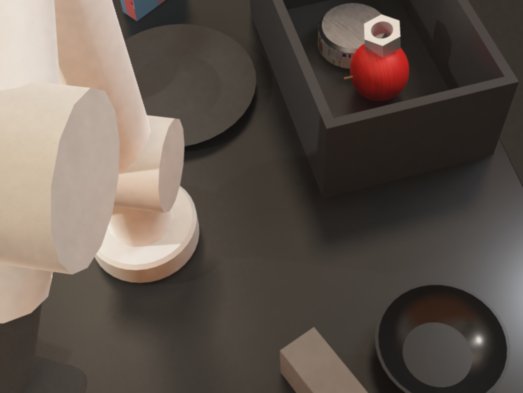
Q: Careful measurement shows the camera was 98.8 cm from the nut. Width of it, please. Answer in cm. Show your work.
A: Distance = 98.8 cm, as given
Edges: (364, 36), (399, 36)
Apparent span = 399 - 364 = 35 px
Focal length ≈ 780 px
Real span = distance * apparent span / focal length = 98.8 * 35 / 780 = 4.4 cm
